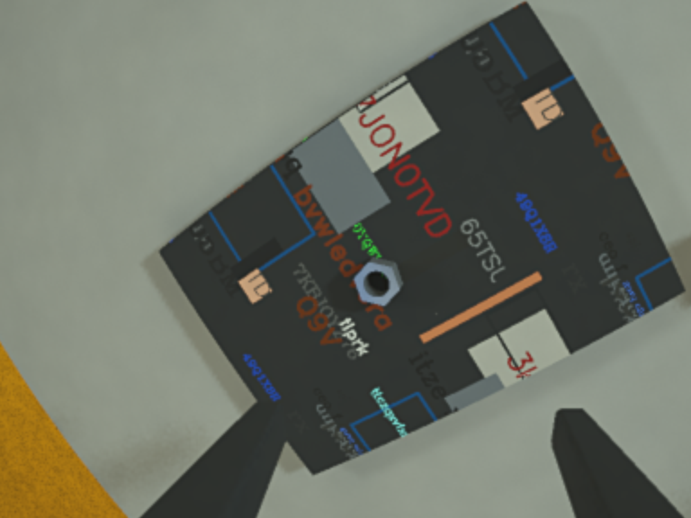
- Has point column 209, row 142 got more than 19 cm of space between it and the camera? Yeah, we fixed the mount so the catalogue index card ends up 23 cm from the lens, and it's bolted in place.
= yes
